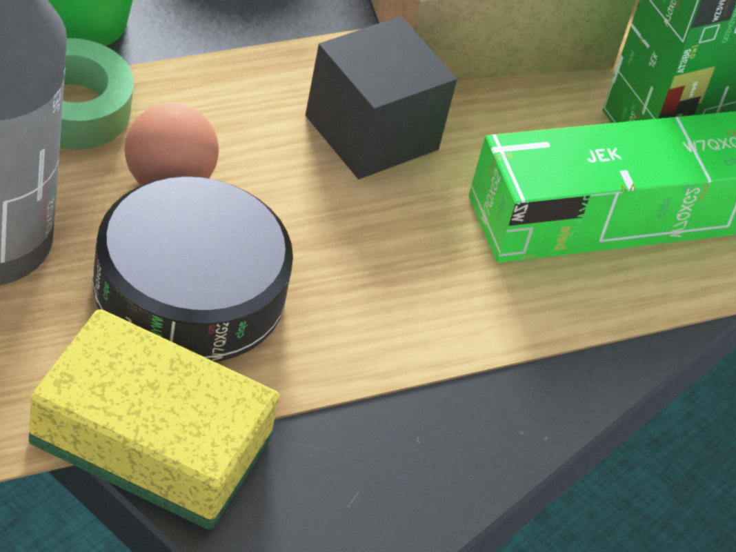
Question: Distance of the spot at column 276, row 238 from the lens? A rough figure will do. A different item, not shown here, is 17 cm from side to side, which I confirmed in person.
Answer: 91 cm

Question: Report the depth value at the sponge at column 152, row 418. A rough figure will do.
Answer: 84 cm

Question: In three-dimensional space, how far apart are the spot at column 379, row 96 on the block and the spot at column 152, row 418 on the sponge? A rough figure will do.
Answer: 21 cm

